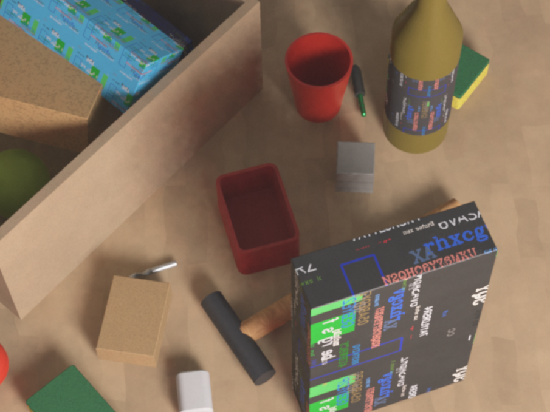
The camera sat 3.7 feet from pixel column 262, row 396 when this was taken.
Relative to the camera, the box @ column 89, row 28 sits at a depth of 3.7 feet.
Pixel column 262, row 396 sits 3.7 feet from the camera.
